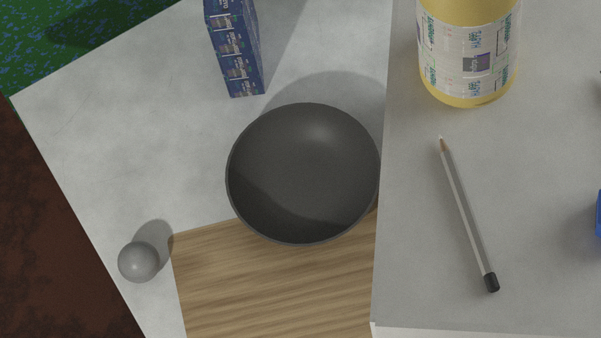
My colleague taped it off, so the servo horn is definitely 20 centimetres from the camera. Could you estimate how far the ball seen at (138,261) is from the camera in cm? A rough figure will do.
146 centimetres
